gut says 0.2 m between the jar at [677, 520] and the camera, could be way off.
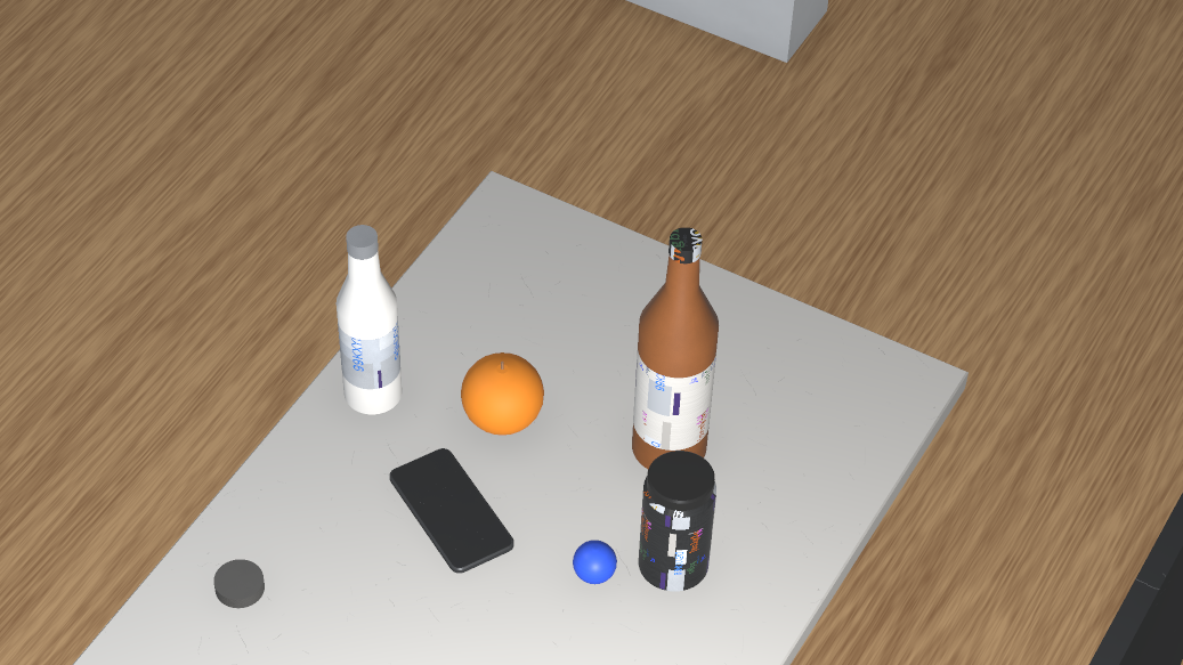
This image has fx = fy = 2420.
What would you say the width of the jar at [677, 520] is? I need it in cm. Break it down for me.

Distance from the camera ≈ 226.5 cm
Opposite edges: (641, 517), (712, 524)
Apparent size = √((712 − 641)² + (524 − 517)²) = 71 px
True size = distance from the camera × apparent size ÷ focal length = 226.5 × 71 ÷ 2420 = 6.6 cm
